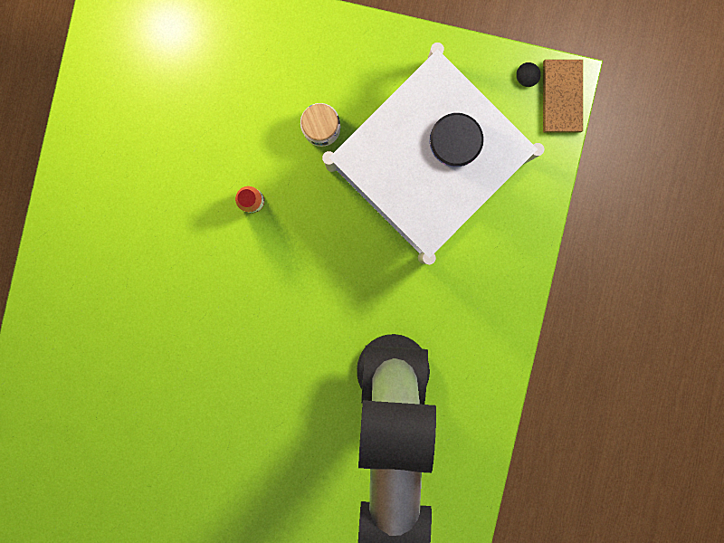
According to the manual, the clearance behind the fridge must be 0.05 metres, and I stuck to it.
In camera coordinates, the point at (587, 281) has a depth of 3.54 metres.
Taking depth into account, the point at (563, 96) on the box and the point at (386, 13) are 0.34 metres apart.
